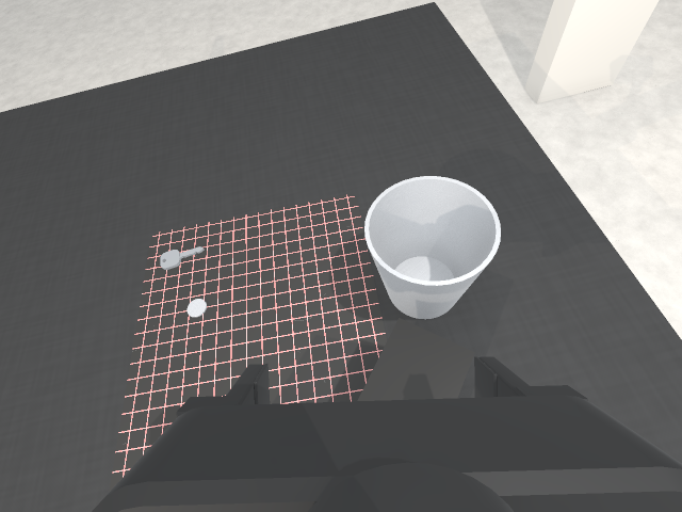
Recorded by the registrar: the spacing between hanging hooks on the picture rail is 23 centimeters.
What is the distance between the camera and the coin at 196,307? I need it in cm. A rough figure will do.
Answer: Maybe 34 centimeters.
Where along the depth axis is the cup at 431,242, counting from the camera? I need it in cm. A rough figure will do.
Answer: The depth is 31 centimeters.
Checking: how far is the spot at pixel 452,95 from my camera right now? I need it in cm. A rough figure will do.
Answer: Its depth is about 44 centimeters.
